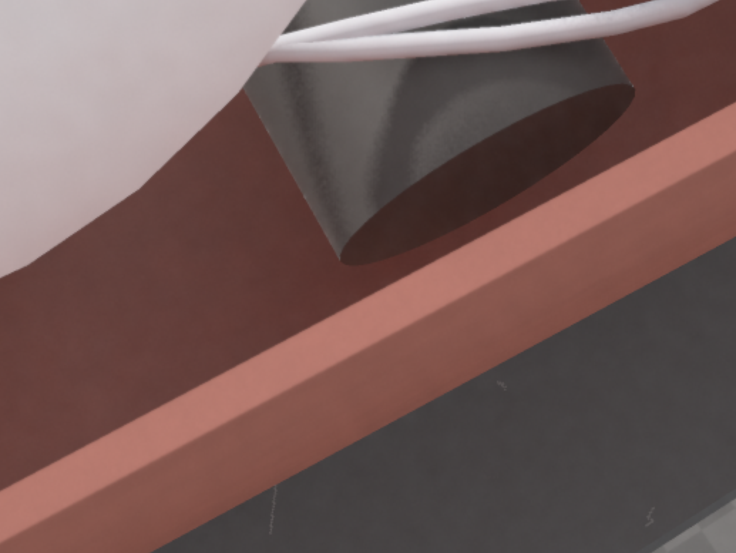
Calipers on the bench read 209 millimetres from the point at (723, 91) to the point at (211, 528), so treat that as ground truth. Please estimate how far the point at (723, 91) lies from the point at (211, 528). Straight line: 209 millimetres.
